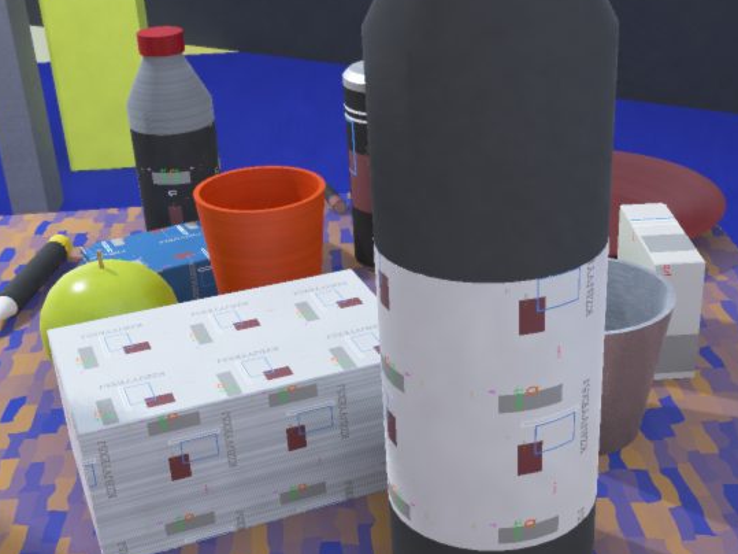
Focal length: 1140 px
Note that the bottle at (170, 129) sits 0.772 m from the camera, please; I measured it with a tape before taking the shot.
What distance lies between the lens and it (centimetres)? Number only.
77.2
